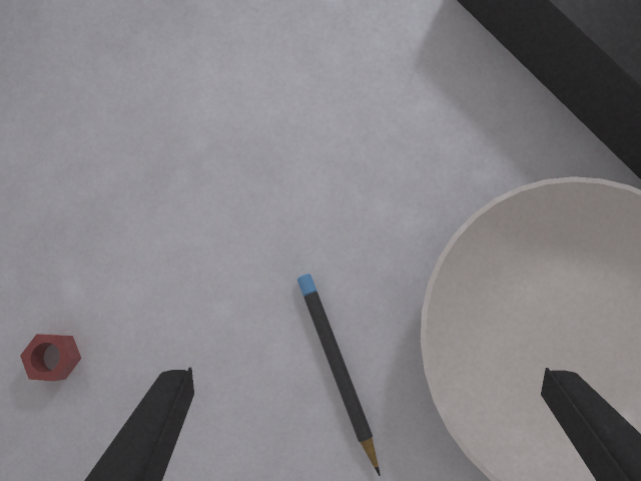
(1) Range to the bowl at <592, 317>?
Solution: I'd say 30.1 centimetres.
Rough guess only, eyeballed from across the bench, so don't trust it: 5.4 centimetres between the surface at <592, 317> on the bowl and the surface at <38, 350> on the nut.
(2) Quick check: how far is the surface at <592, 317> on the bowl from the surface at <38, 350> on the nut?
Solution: The distance is about 32.9 centimetres.
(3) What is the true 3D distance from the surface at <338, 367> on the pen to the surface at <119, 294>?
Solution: Straight line: 14.1 centimetres.
